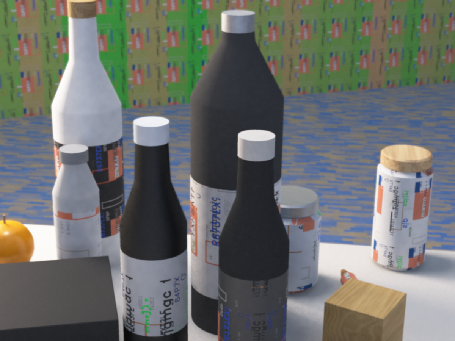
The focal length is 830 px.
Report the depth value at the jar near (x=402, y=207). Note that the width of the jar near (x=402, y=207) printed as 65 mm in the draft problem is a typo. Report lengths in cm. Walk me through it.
Physical span ≈ 6.1 cm
Endpoints: (374, 204), (429, 210)
Span in pixels = sqrt((429 - 374)^2 + (210 - 204)^2) = 55 px
Distance from the camera = focal length * physical span / span in pixels = 830 * 6.1 / 55 = 92.1 cm
